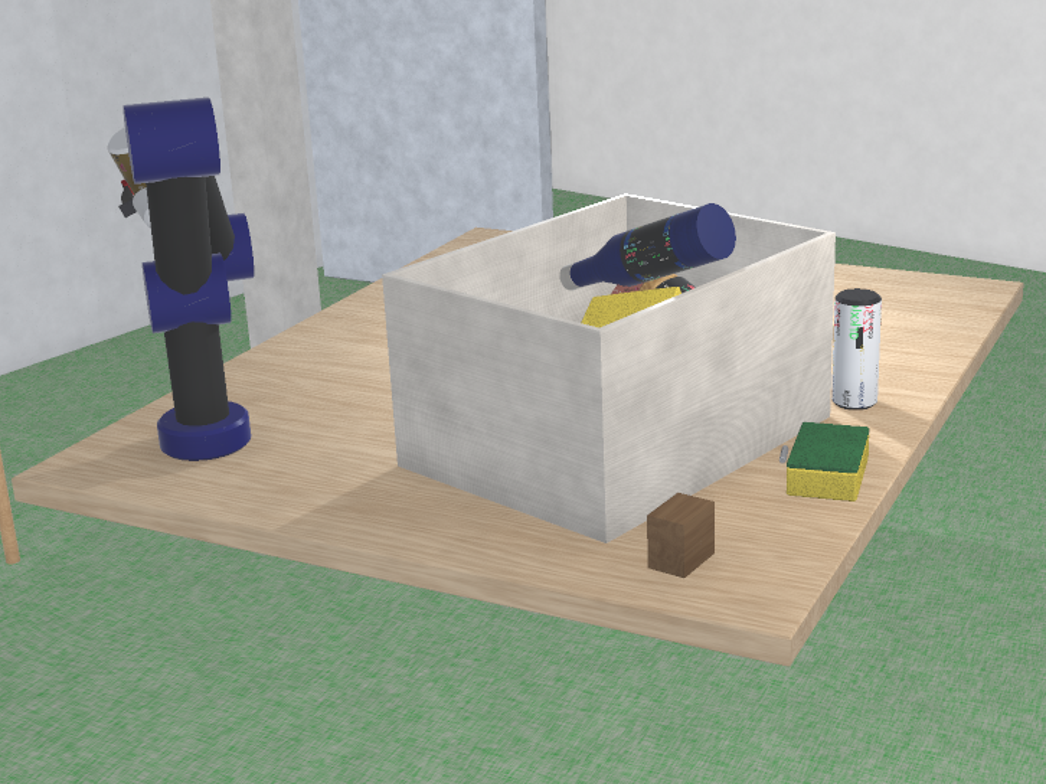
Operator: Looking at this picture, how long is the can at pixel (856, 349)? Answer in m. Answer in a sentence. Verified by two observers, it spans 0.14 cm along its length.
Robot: It looks closer to 0.14 meters, so I'd double-check that 0.14 cm.
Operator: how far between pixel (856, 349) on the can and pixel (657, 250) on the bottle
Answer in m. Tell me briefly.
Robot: Just about 0.29 meters.
